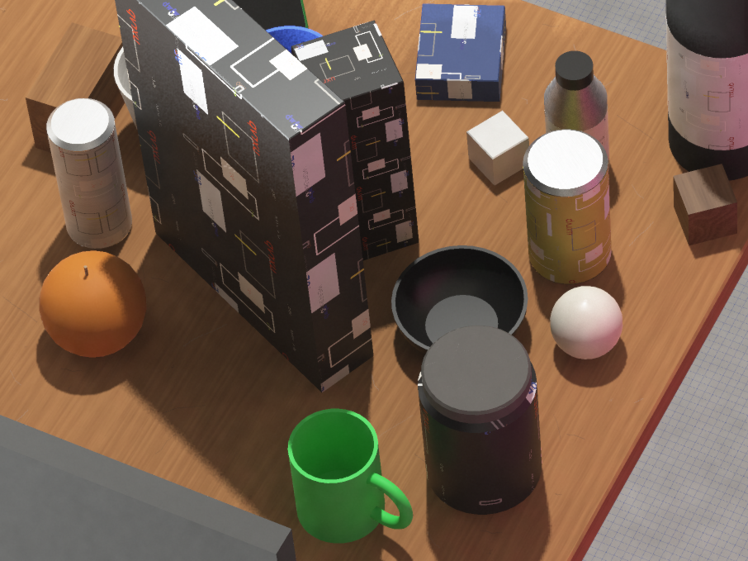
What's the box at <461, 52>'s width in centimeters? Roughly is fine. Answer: 7 centimeters
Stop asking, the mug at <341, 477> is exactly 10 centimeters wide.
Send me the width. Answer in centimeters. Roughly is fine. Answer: 10 centimeters
